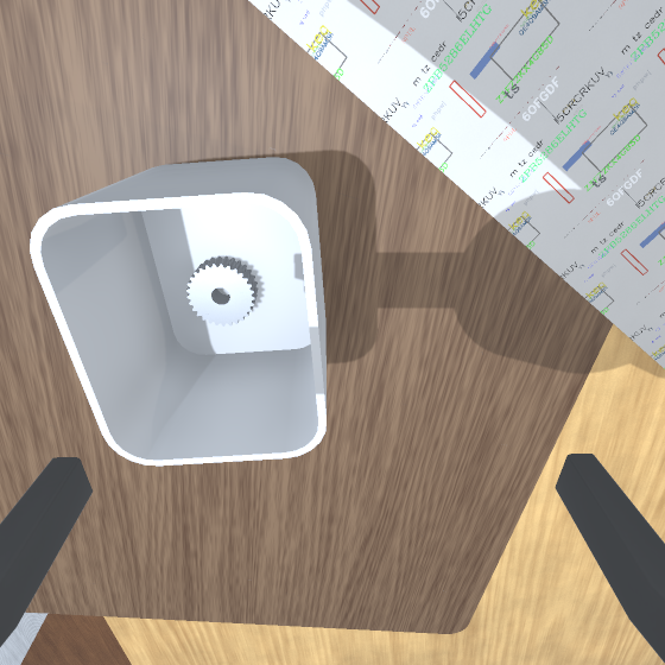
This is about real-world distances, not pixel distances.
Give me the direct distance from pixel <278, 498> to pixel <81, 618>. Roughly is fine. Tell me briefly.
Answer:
Just about 178cm.
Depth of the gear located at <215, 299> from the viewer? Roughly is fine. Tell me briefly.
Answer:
Depth: 22cm.
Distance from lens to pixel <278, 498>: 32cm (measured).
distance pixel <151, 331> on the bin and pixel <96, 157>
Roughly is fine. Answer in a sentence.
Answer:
It comes to 9cm.
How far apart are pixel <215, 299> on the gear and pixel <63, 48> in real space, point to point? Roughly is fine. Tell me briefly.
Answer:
Straight line: 13cm.
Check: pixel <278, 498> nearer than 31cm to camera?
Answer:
no
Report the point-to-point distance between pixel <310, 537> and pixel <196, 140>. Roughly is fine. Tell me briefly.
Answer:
29cm
